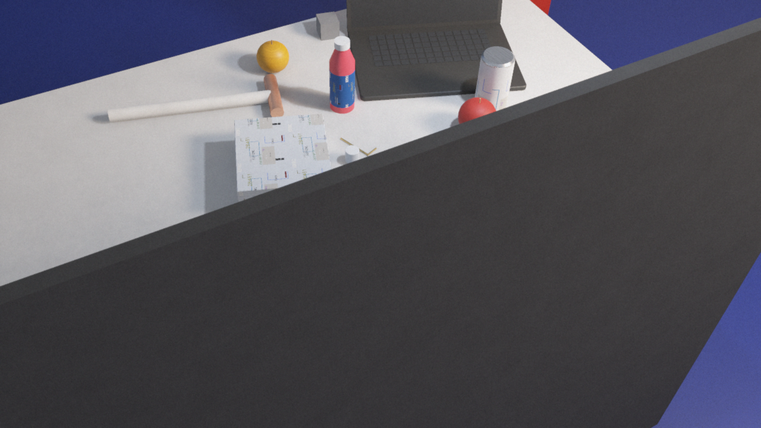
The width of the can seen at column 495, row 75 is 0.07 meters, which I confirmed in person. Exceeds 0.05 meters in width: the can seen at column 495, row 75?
Yes
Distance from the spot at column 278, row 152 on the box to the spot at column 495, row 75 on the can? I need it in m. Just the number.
0.49
